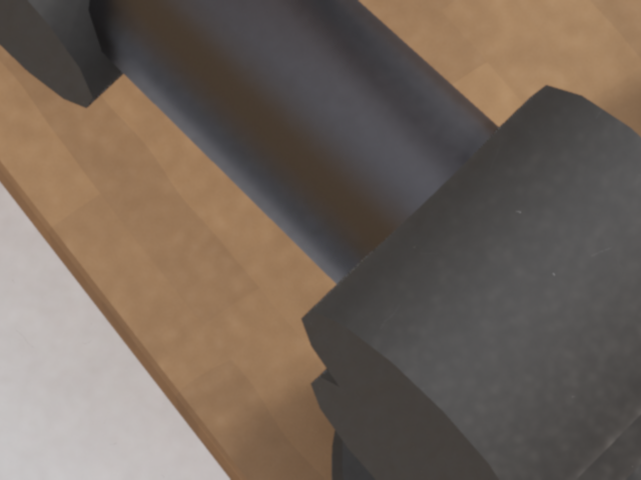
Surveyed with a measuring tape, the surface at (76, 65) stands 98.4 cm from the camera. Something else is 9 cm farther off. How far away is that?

107.4 cm.

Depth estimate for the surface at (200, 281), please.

109.5 cm.

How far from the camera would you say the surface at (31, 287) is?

164 cm.

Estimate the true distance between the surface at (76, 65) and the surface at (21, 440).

65.5 cm.

